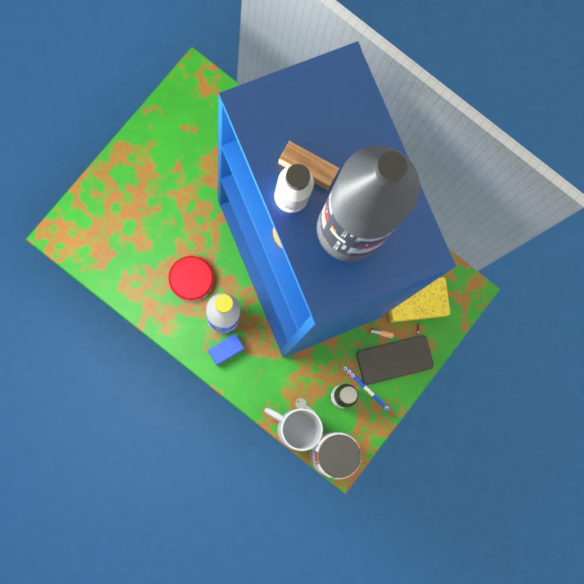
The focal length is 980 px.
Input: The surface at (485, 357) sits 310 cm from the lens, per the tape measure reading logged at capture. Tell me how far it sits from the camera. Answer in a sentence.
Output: The distance from the camera to the surface at (485, 357) is 310 cm.
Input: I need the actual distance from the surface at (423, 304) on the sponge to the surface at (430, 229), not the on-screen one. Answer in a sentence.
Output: The vector from the surface at (423, 304) on the sponge to the surface at (430, 229) has a length of 72.1 cm.
